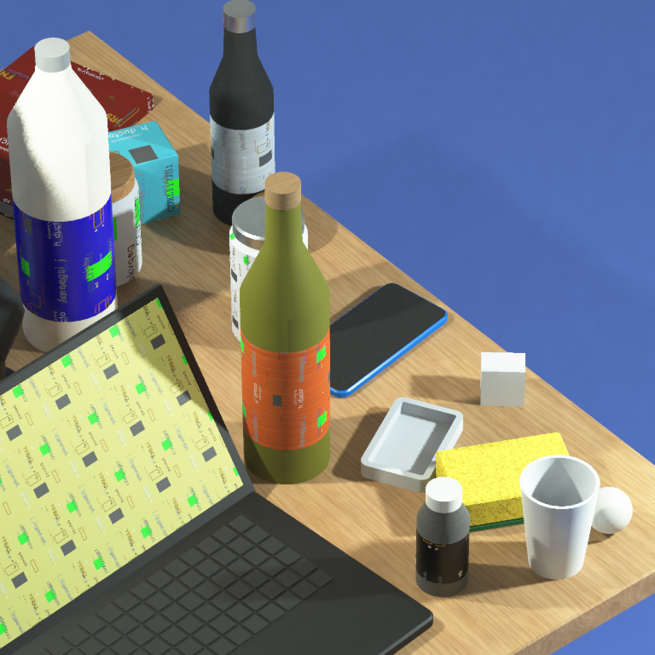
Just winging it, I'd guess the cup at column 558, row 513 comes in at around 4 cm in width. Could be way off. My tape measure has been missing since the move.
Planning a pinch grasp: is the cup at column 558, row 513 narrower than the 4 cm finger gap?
No.
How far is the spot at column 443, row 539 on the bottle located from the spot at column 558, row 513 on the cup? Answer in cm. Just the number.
10
